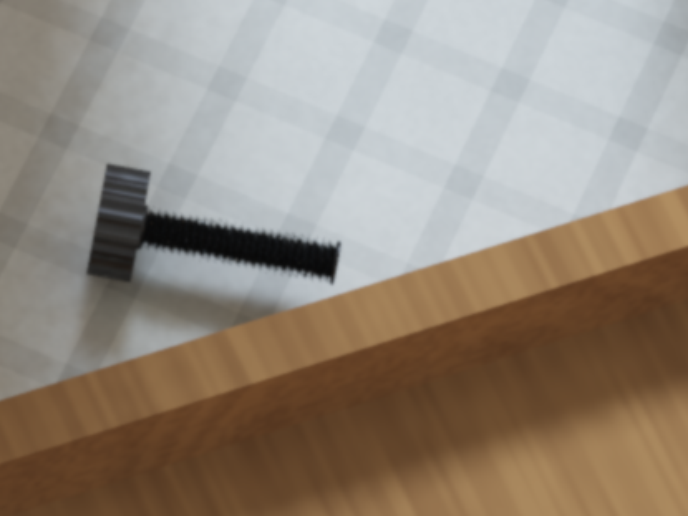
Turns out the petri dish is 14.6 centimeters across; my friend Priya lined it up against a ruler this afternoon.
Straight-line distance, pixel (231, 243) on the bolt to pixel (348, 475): 2.3 centimeters.
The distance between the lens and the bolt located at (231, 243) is 58.4 centimeters.
